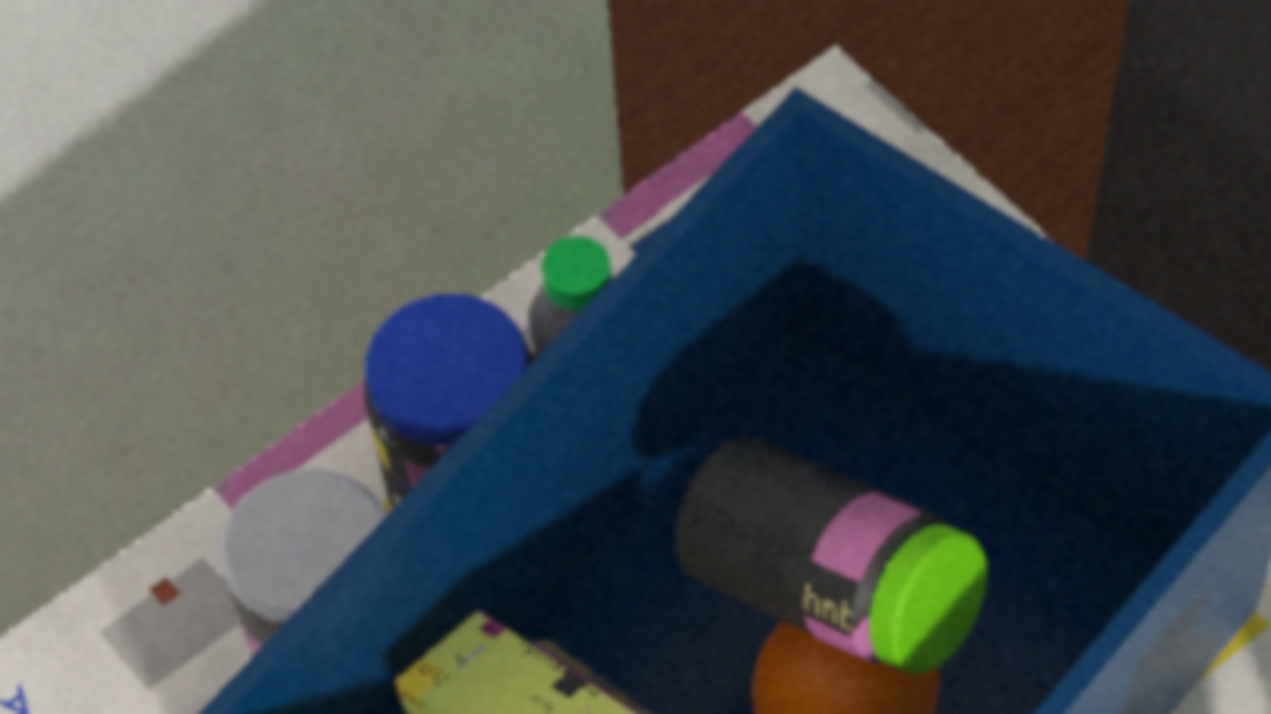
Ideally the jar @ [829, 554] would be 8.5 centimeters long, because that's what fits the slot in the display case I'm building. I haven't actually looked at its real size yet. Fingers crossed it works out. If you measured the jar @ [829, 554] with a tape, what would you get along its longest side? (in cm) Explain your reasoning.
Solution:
Depth ≈ 116.2 cm
Edges: (683, 493), (973, 618)
Span in pixels = √((973 − 683)² + (618 − 493)²) = 316 px
Focal length ≈ 2860 px
Actual span = depth × span in pixels / focal length = 116.2 × 316 / 2860 = 12.8 cm
